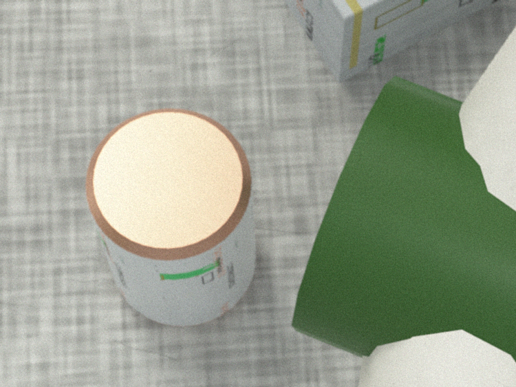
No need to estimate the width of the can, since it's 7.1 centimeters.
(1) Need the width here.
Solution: 7.1 centimeters.
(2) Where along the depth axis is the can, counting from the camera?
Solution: 60.1 centimeters.
